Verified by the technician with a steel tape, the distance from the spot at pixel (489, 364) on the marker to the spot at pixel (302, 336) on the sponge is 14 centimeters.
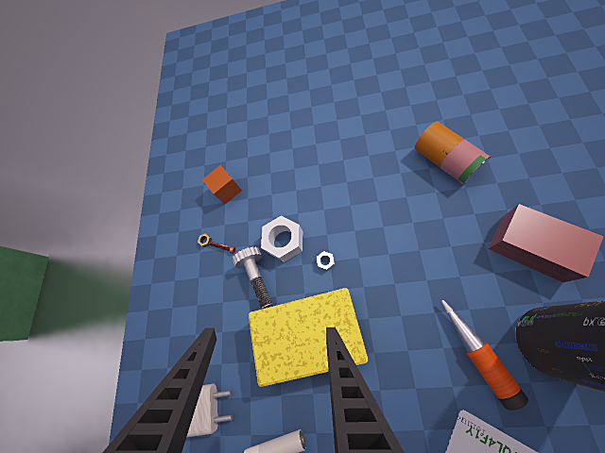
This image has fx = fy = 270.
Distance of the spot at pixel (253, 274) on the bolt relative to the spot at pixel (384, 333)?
12.9 centimeters
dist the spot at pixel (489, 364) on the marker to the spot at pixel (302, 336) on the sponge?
14 centimeters
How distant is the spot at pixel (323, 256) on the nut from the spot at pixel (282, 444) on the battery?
15.6 centimeters
